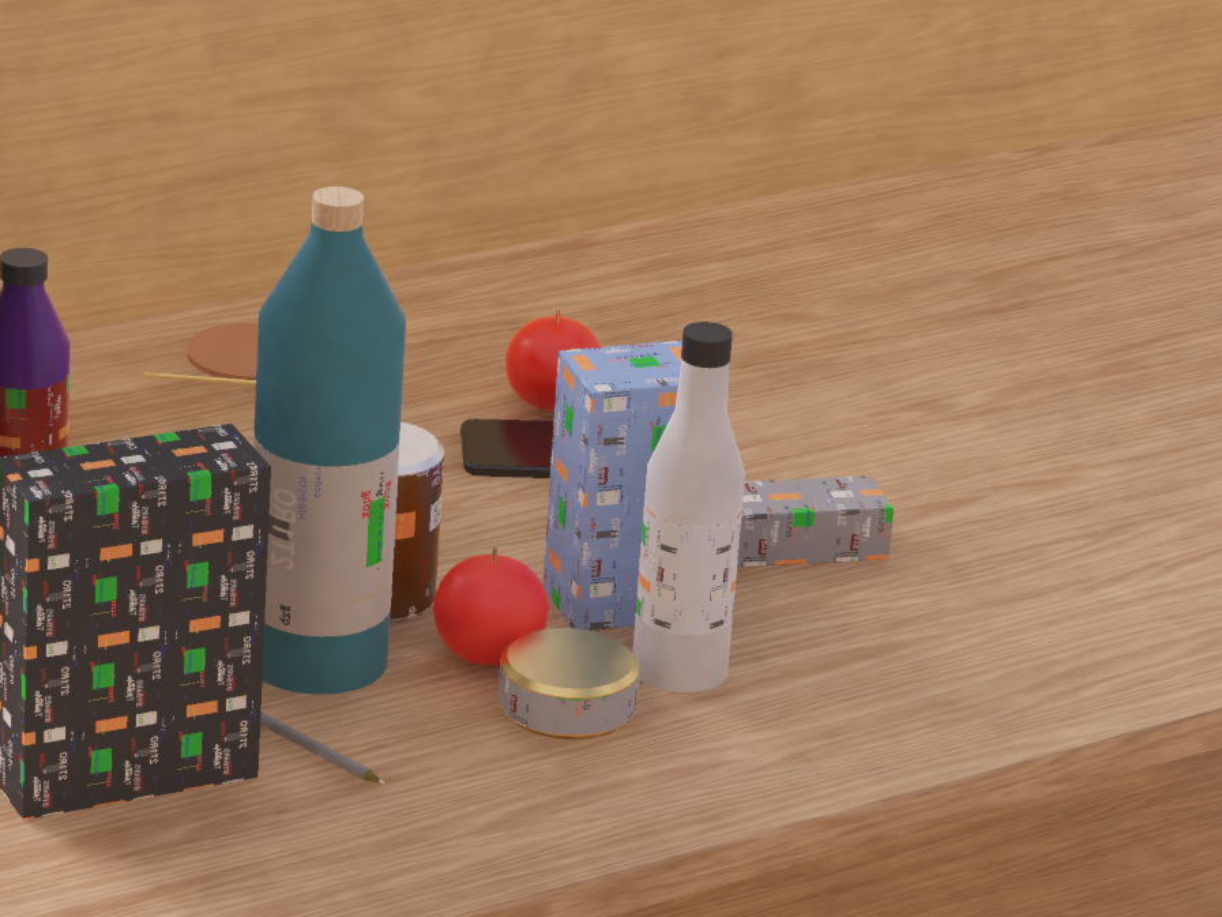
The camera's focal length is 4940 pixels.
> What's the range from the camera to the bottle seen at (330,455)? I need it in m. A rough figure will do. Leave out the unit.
2.9
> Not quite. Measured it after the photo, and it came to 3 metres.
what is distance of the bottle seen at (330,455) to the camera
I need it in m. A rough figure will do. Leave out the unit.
3
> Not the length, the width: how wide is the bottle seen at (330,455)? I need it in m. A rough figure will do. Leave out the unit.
0.1
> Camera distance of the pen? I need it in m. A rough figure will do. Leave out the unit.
3
